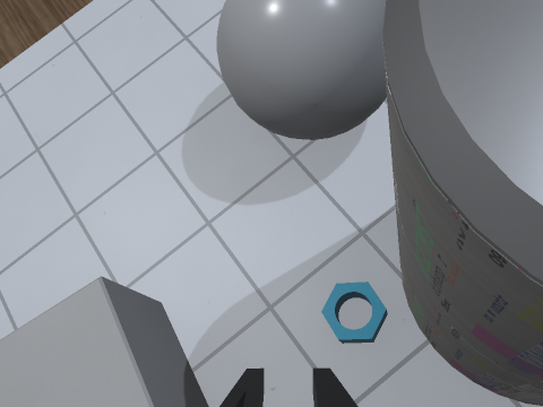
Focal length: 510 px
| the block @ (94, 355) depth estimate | 12.8 centimeters |
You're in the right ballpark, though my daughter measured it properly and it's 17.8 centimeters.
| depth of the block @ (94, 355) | 17.8 centimeters |
